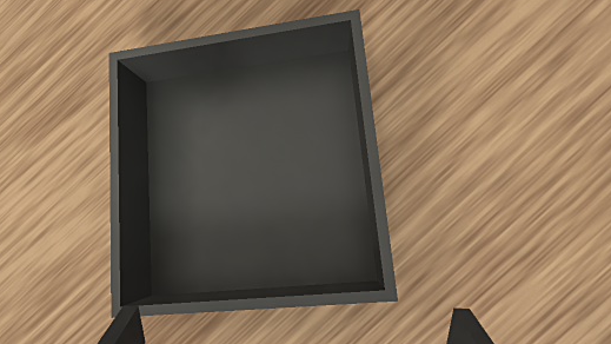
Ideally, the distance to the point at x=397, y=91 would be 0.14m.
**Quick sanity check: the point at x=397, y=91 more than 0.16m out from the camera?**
yes

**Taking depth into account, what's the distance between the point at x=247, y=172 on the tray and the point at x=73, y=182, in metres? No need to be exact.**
0.11

